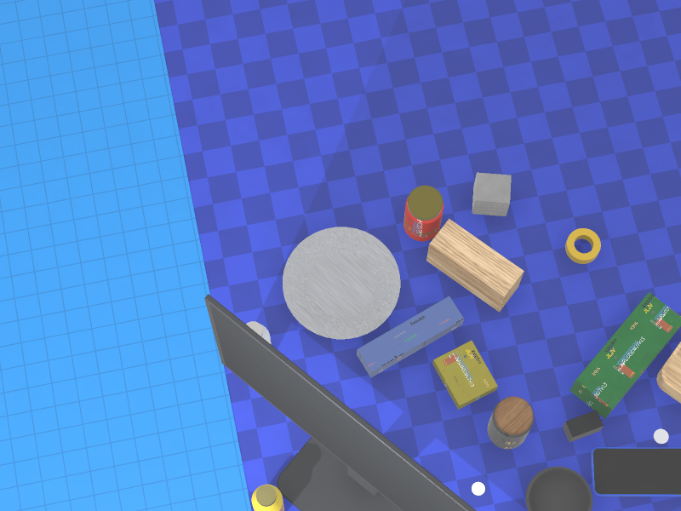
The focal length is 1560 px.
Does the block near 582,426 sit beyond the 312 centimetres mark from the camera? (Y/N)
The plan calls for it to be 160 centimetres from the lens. N
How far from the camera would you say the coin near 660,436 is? 248 centimetres or so.
